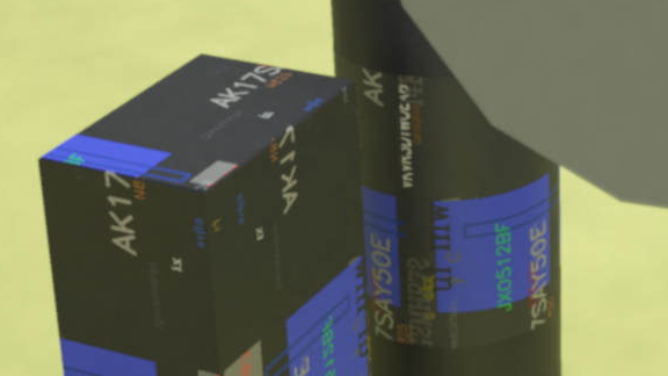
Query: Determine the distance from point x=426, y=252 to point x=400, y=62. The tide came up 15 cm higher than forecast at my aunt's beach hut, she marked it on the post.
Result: 7.9 cm
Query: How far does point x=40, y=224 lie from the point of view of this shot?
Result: 106.5 cm
